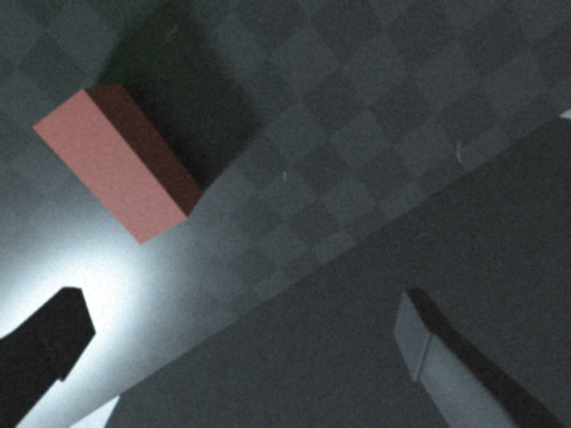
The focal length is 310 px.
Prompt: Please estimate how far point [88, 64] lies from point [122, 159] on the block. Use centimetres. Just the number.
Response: 5.6

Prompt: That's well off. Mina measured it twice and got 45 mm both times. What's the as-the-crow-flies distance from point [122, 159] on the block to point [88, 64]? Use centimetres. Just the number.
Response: 4.5

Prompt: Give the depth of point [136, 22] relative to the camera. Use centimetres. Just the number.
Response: 11.8

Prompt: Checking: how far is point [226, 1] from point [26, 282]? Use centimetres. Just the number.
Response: 17.6

